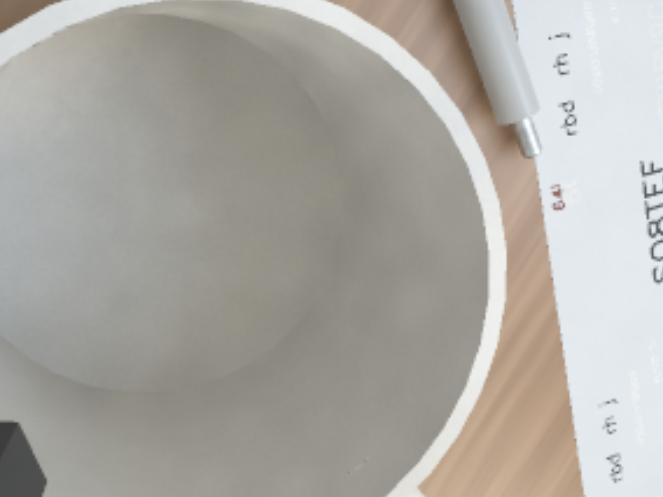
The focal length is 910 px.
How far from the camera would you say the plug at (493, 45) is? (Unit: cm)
21.1
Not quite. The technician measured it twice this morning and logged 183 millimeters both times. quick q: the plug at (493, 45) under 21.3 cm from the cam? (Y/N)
Y
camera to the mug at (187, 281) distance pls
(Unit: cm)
18.2
